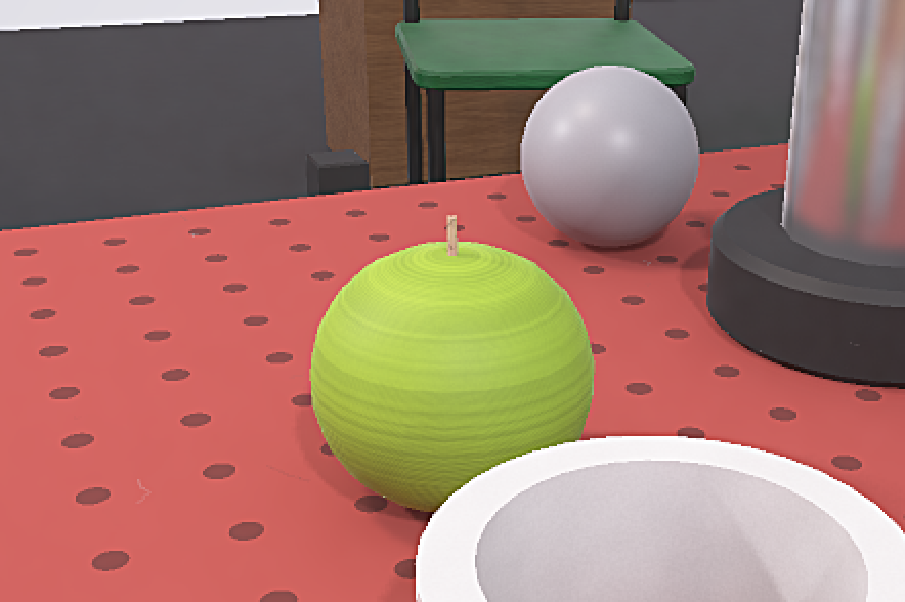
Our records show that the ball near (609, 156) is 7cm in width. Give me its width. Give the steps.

True span = 7.0 cm (given)
So the width is 7.0 cm.
